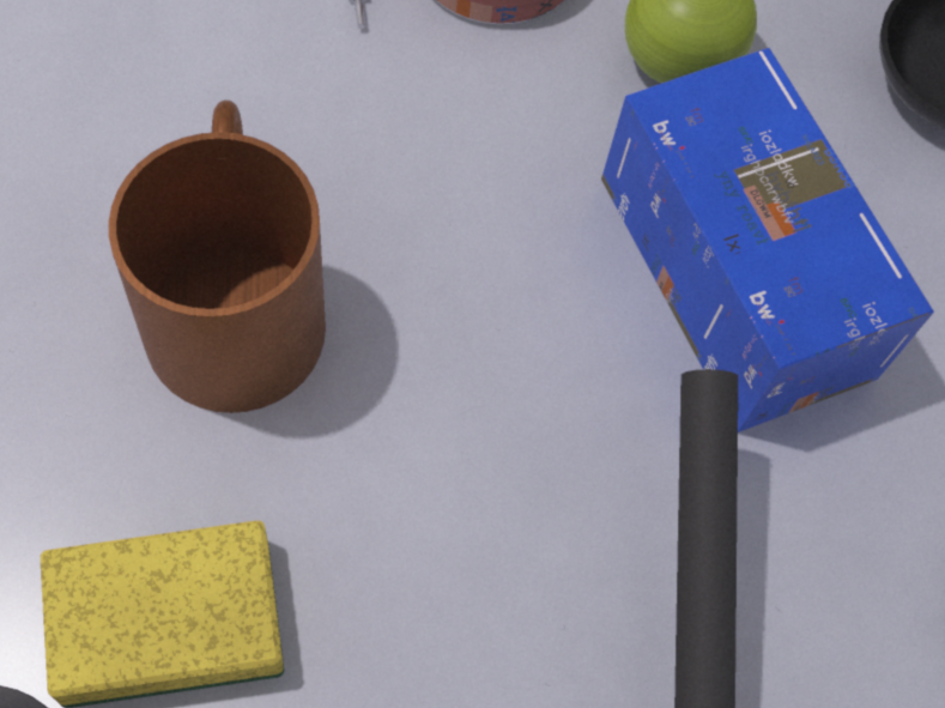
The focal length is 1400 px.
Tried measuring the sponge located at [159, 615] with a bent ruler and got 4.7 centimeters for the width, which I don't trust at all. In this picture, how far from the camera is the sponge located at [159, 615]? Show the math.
True size ≈ 6.2 cm
Edge pixels: (146, 535), (168, 693)
Size in pixels = √((168 - 146)² + (693 - 535)²) = 160 px
Depth = focal length · true size / size in pixels = 1400 · 6.2 / 160 = 54.2 cm
